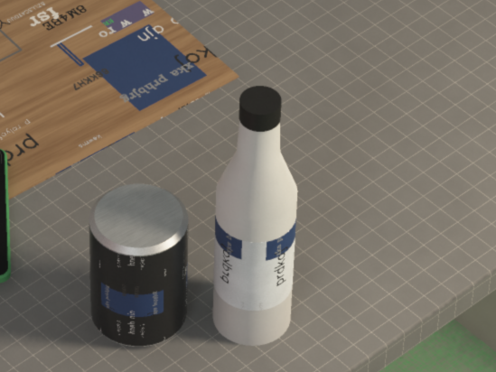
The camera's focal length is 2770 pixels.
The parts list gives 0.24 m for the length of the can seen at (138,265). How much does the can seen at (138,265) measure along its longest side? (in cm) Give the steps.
True span = 24.0 cm (as stated)
So the length is 24.0 cm.
